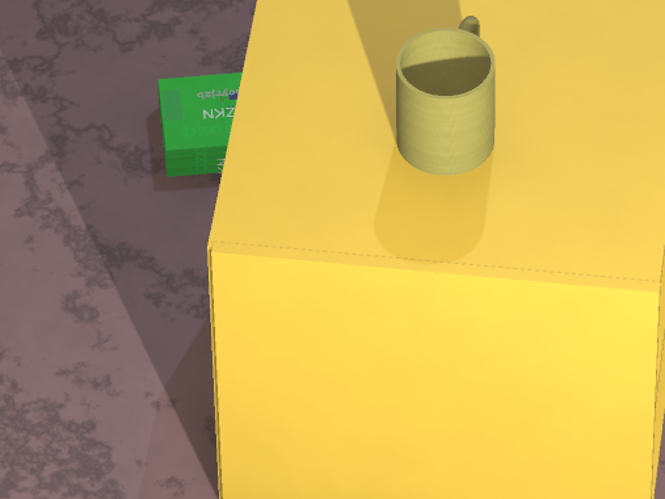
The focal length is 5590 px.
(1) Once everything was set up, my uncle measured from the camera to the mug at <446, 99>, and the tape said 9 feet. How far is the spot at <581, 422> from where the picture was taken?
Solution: around 9.2 feet
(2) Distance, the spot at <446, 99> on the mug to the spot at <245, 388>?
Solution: around 0.6 feet
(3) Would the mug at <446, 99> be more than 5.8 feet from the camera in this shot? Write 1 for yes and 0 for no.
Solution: 1
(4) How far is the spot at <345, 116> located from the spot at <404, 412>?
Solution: around 0.5 feet
